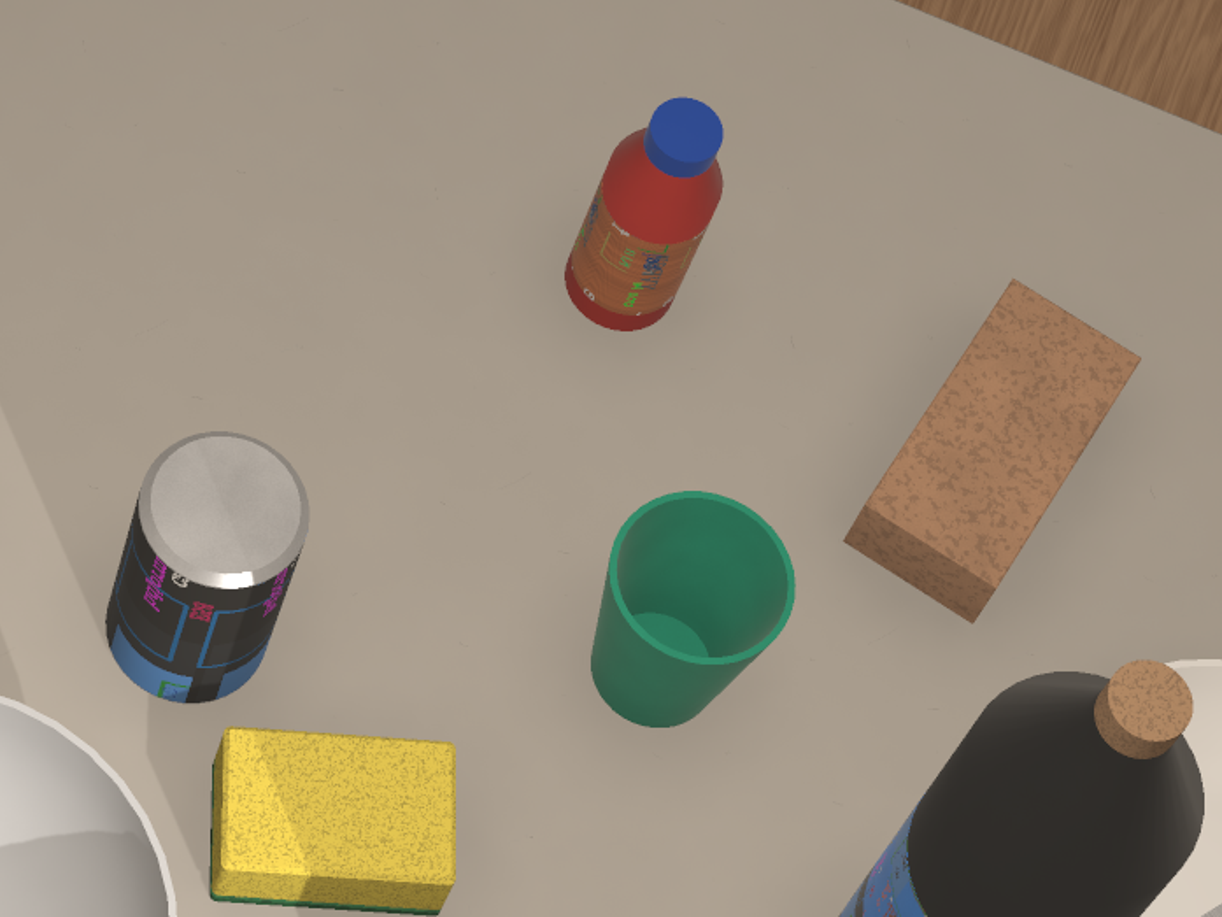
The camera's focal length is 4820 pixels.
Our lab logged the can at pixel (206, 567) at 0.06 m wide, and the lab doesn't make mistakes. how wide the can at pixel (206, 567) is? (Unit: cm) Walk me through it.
Actual size ≈ 6.0 cm (given)
Answer: 6.0 cm
